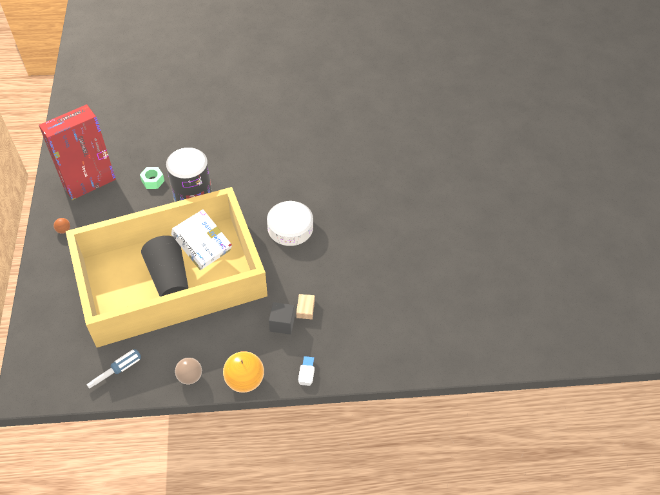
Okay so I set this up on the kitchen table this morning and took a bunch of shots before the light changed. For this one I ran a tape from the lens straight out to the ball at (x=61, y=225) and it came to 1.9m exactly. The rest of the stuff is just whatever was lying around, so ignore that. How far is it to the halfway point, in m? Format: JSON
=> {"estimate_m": 0.95}
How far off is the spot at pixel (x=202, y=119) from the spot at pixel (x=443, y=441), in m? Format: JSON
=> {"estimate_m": 1.33}
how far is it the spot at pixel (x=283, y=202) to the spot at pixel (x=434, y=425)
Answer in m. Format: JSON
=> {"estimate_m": 1.12}
